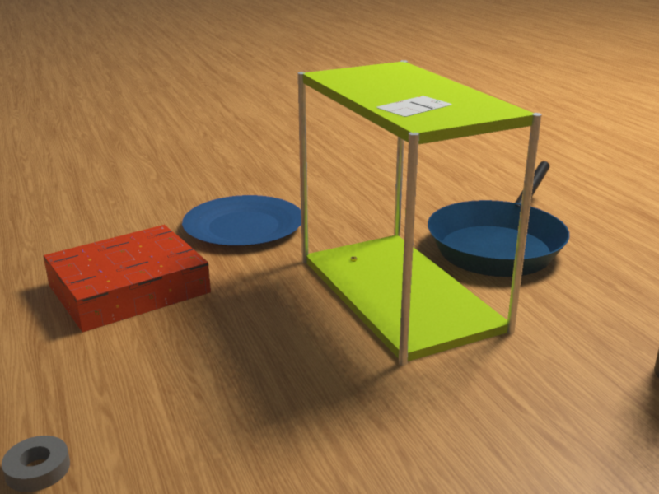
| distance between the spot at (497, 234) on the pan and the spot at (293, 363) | 52.9cm. |
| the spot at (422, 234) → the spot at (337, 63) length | 137.2cm. |
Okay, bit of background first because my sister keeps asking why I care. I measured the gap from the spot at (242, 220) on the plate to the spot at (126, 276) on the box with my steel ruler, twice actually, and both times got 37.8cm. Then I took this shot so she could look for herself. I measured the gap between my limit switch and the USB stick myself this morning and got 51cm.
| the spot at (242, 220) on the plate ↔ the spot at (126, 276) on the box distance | 37.8cm. |
